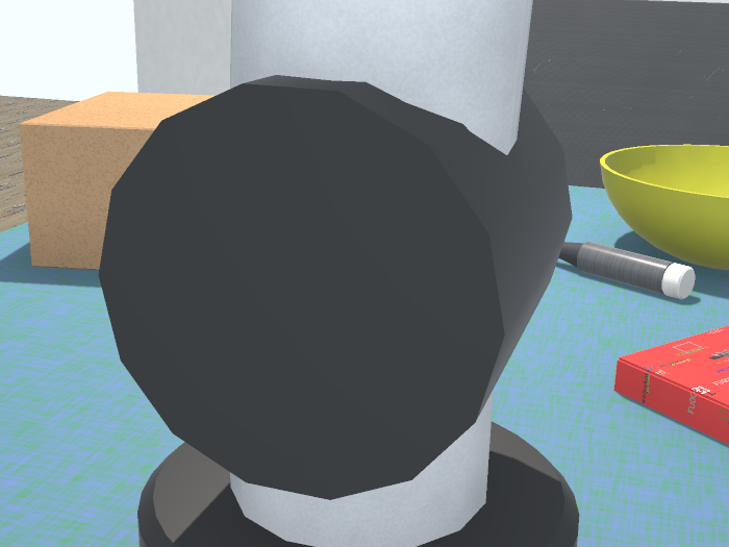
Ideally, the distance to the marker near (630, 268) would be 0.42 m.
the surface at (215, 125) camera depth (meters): 0.19
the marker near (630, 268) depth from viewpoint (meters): 0.52
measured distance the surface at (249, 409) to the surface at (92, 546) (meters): 0.11
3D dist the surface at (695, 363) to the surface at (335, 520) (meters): 0.22
